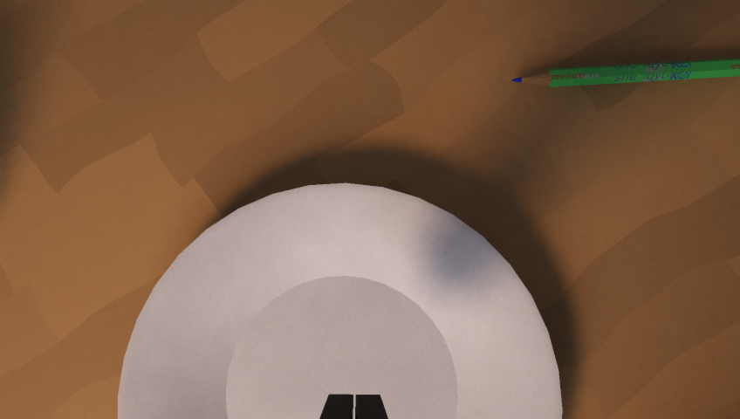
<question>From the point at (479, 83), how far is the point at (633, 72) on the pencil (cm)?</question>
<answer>about 6.5 centimetres</answer>
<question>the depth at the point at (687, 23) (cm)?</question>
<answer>about 24 centimetres</answer>
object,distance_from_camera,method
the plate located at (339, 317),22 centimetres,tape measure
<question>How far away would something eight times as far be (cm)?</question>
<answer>176 centimetres</answer>
